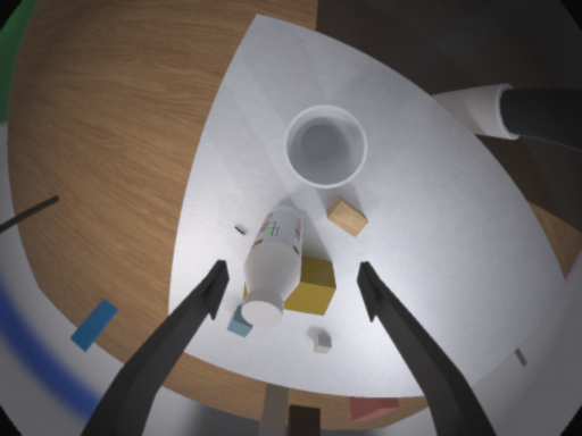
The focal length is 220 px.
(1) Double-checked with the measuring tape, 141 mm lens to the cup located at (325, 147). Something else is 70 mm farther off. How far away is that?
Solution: 211 mm
